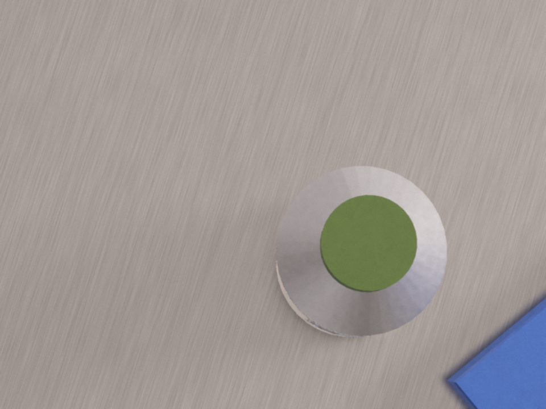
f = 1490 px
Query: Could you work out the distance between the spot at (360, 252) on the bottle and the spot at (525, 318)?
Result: Roughly 0.137m.
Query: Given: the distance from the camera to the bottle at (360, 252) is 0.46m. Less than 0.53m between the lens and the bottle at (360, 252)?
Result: Yes
